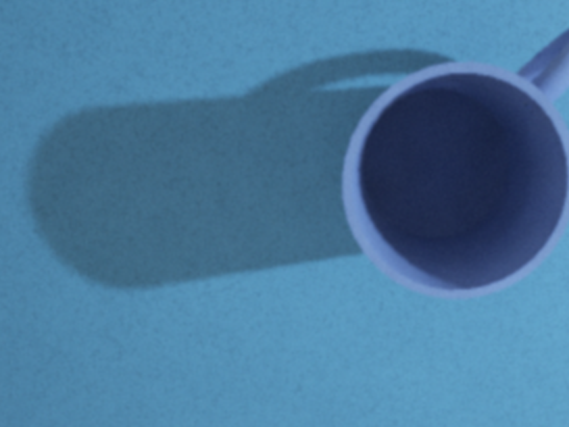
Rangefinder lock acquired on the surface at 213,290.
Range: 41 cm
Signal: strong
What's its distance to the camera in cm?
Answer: 41 cm.
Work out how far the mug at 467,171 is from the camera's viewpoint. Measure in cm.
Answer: 36 cm.
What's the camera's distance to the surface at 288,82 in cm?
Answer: 38 cm.
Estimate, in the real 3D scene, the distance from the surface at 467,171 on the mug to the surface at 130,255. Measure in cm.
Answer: 23 cm.
